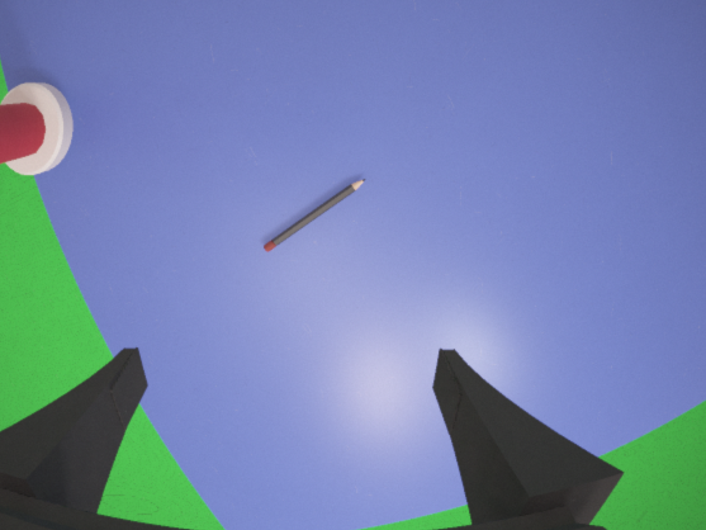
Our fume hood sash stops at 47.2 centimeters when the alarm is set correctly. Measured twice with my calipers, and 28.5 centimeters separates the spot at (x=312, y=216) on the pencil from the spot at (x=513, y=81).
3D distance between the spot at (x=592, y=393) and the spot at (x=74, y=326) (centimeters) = 204
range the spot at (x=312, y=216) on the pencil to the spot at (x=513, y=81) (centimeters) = 28.5
